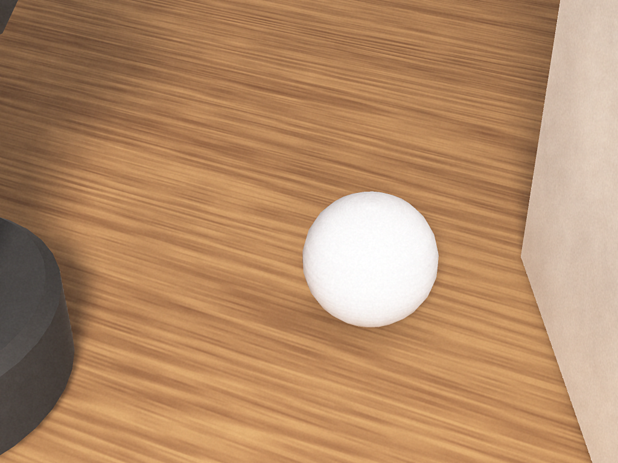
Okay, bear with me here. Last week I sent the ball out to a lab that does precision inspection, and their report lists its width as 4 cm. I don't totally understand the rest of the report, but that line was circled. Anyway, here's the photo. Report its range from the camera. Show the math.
Real size = 4.0 cm (as stated)
Edge pixels: (303, 259), (437, 259)
Size in pixels = 437 - 303 = 134 px
Focal length ~ 1030 px
Distance from the camera = focal length * real size / size in pixels = 1030 * 4.0 / 134 = 30.7 cm
